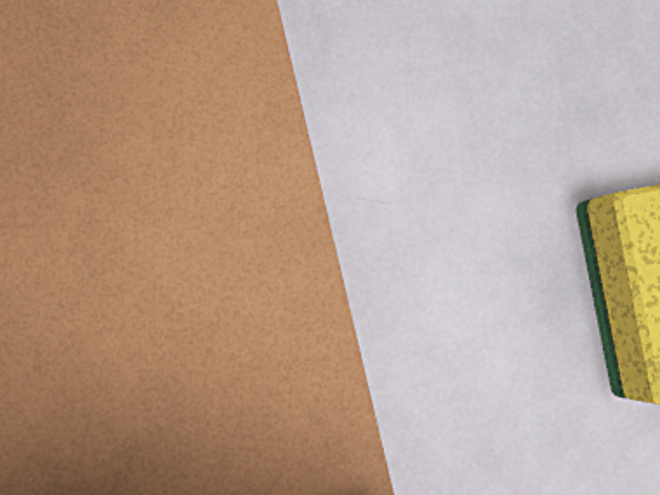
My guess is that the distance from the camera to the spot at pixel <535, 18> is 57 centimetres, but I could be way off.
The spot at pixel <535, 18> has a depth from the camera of 26 centimetres.
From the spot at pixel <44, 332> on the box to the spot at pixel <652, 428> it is 22 centimetres.
